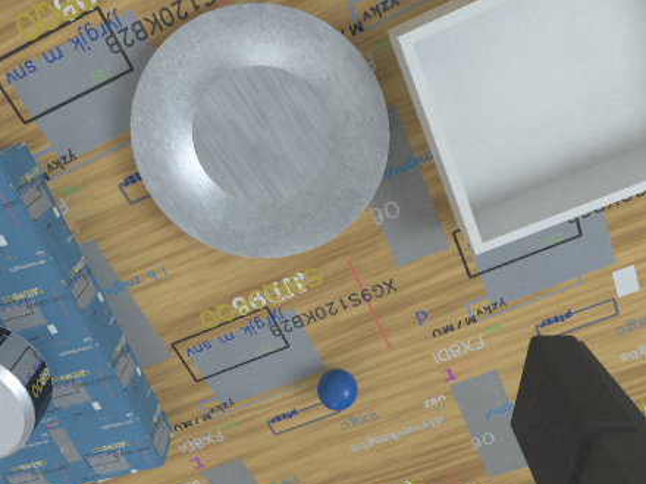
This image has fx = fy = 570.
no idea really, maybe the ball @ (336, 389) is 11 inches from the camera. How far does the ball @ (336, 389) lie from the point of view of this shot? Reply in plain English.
Along the camera's viewing axis, the ball @ (336, 389) is 14.5 inches out.
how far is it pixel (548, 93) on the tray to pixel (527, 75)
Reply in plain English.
The vector from pixel (548, 93) on the tray to pixel (527, 75) has a length of 0.6 inches.
